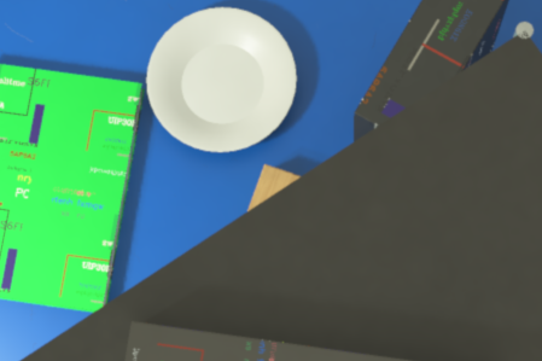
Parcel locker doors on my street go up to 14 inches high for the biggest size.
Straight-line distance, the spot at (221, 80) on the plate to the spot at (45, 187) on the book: 8 inches.
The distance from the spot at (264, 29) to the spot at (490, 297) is 25 inches.
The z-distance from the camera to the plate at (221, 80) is 52 inches.
